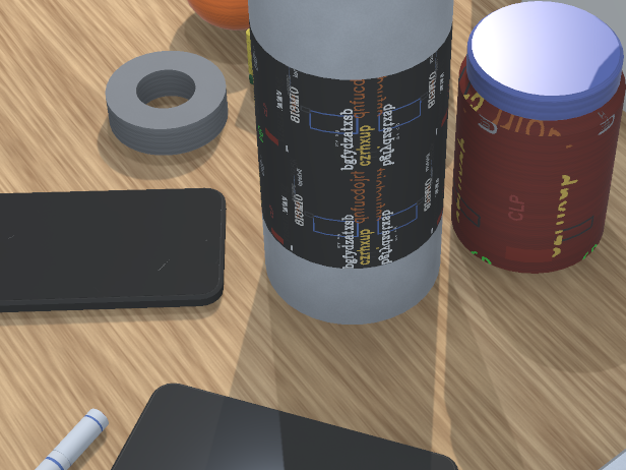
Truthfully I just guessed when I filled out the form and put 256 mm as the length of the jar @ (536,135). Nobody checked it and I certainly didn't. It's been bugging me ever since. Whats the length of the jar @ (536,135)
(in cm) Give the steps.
Distance ≈ 75.0 cm
Edges: (513, 271), (554, 3)
Size in the image = √((554 - 513)² + (271 - 3)²) = 271 px
Focal length ≈ 1550 px
Physical size = distance × size in the image / focal length = 75.0 × 271 / 1550 = 13.1 cm
